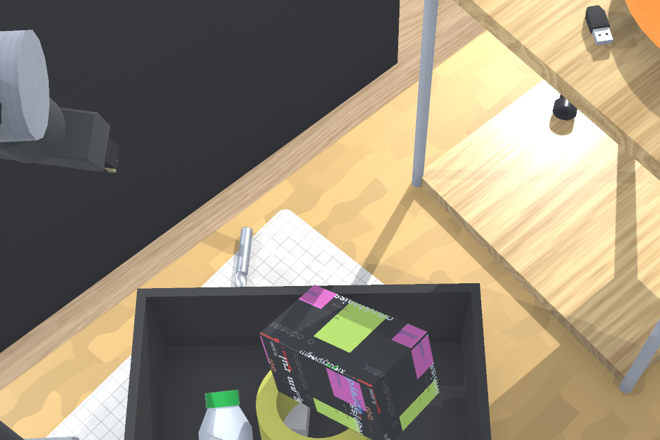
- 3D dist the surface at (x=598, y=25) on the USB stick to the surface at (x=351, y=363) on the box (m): 0.32
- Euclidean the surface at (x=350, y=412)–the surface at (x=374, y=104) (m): 1.11
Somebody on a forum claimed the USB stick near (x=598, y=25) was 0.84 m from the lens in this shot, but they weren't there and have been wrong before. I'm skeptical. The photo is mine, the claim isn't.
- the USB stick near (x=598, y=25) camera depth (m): 0.81
